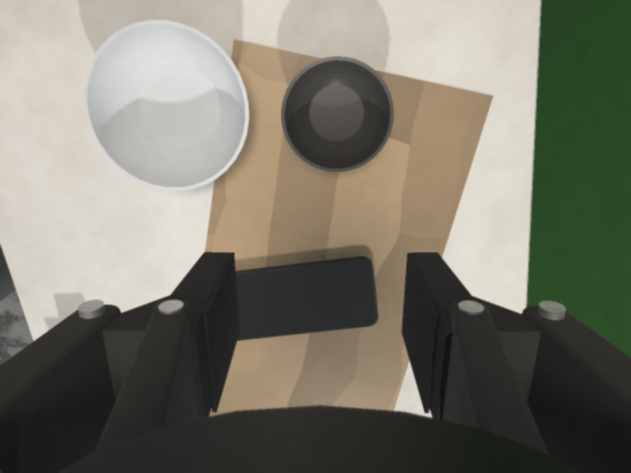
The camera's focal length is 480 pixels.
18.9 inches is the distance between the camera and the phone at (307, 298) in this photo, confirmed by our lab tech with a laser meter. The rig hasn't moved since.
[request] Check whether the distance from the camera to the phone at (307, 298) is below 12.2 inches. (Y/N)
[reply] N.
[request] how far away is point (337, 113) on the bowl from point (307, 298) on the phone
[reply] Going straight from point (307, 298) on the phone to point (337, 113) on the bowl covers 7.1 inches.
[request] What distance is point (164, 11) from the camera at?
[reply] The camera depth at point (164, 11) is 15.9 inches.
